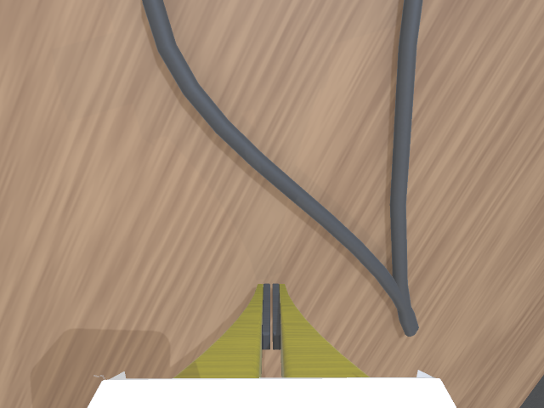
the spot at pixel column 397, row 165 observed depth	0.119 m
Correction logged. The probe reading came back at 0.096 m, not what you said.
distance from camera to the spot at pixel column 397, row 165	0.096 m
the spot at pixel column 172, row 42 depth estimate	0.077 m
